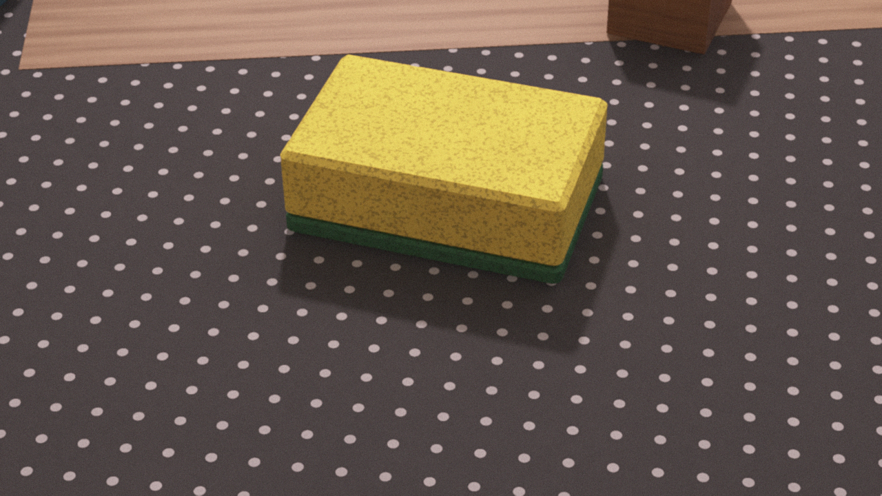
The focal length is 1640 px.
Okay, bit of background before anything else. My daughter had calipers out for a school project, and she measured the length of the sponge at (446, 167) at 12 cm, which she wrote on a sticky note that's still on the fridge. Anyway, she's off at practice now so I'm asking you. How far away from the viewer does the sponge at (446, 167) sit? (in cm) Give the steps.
True span ≈ 12.0 cm (from the question)
Edges: (293, 134), (595, 194)
Apparent span = √((595 − 293)² + (194 − 134)²) = 308 px
Distance from the camera = focal length × true span / apparent span = 1640 × 12.0 / 308 = 63.9 cm
